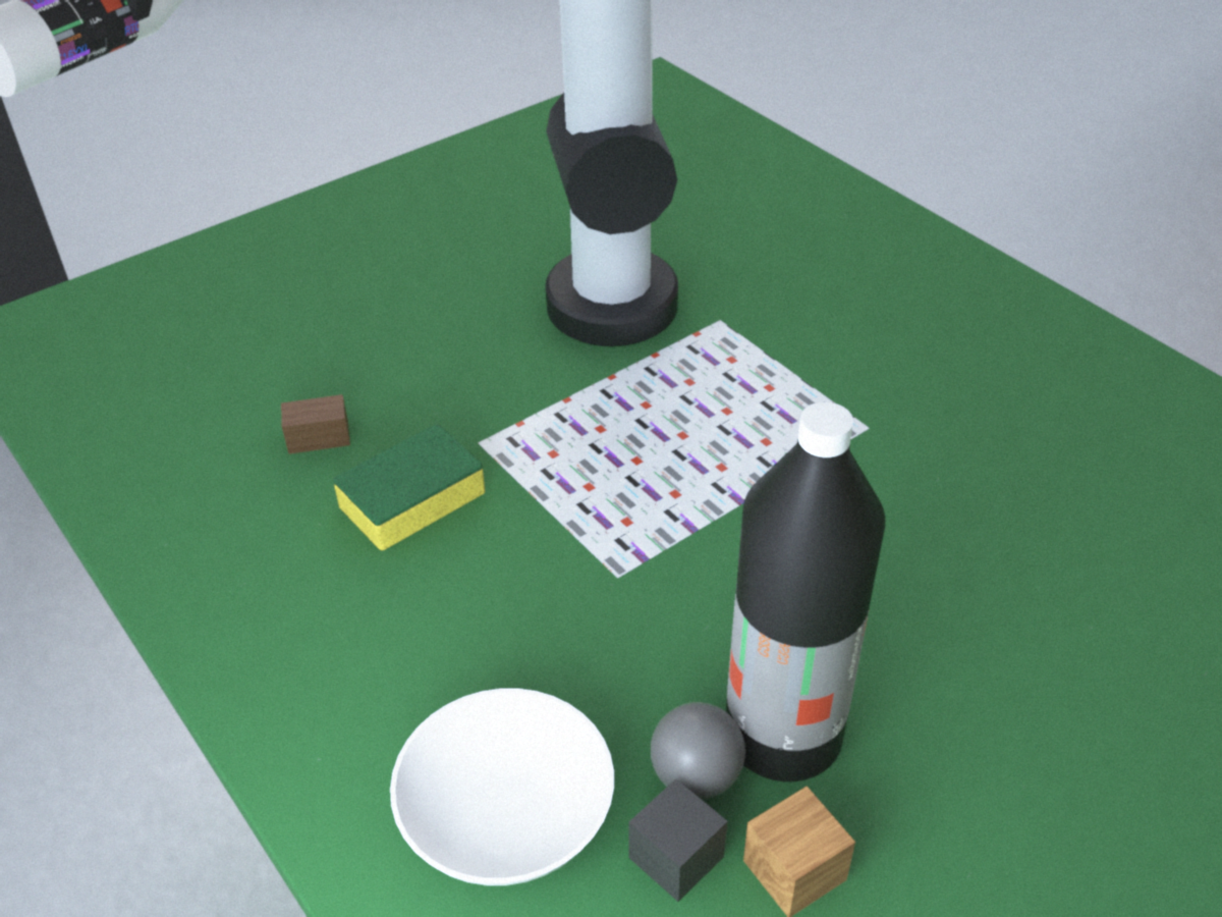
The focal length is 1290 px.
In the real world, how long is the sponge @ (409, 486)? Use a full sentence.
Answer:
Along its longest axis, the sponge @ (409, 486) measures 0.116 m.
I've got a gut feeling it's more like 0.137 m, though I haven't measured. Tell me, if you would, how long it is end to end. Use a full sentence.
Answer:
The span of the sponge @ (409, 486) along its longest direction is 0.116 m.
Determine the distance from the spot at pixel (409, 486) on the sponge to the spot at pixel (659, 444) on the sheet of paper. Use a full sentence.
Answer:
Taking depth into account, the spot at pixel (409, 486) on the sponge and the spot at pixel (659, 444) on the sheet of paper are 0.236 m apart.
